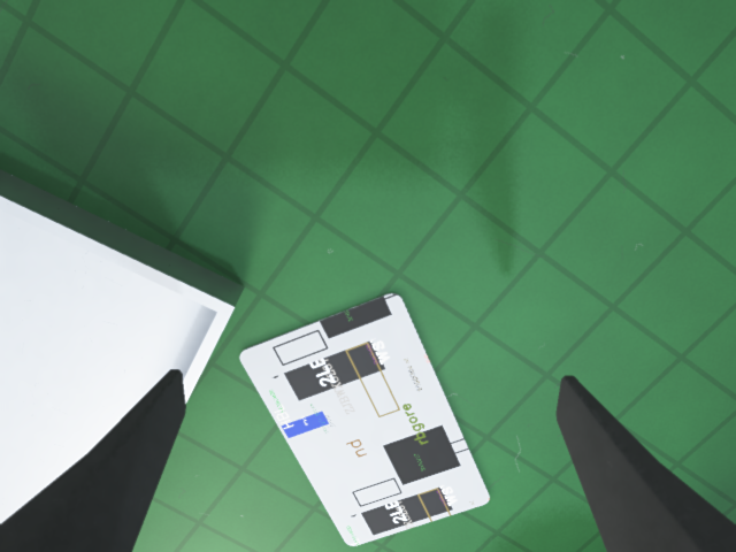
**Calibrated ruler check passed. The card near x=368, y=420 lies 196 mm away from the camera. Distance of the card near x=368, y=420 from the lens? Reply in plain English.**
It's 196 mm away.

